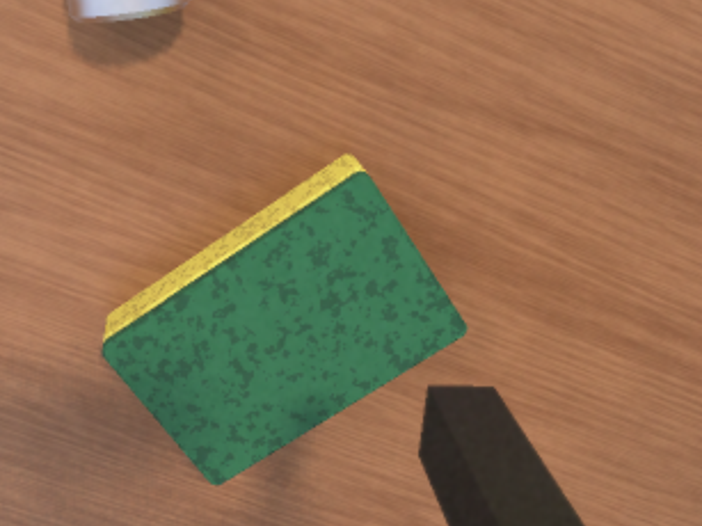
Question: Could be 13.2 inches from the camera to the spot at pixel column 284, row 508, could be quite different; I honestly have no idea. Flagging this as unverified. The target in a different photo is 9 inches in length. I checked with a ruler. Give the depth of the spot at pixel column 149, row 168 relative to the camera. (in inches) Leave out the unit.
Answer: 9.9

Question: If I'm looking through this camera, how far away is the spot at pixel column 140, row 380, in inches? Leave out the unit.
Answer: 9.8

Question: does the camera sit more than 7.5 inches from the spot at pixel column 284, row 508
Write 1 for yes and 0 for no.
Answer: 1

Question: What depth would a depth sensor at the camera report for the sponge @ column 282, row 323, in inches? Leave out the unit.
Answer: 9.8

